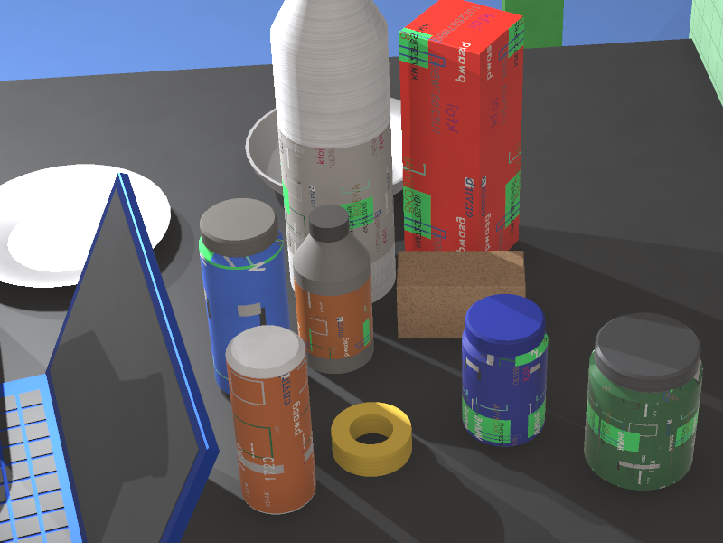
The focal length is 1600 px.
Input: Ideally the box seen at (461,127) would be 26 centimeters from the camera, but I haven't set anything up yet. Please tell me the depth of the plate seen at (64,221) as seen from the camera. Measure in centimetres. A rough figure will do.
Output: 140 centimeters
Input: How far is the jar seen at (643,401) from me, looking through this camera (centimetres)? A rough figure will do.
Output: 107 centimeters
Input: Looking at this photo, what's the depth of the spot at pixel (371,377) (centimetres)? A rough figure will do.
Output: 123 centimeters
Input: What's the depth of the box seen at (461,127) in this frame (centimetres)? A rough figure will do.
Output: 124 centimeters
